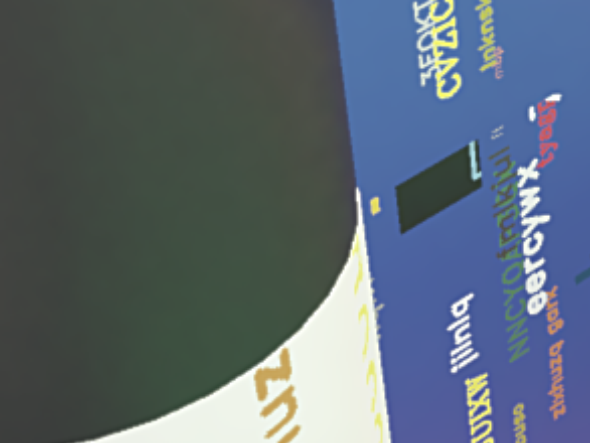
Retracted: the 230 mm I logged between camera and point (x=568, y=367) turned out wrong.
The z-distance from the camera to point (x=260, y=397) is 195 mm.
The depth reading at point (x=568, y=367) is 298 mm.
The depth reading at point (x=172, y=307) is 184 mm.
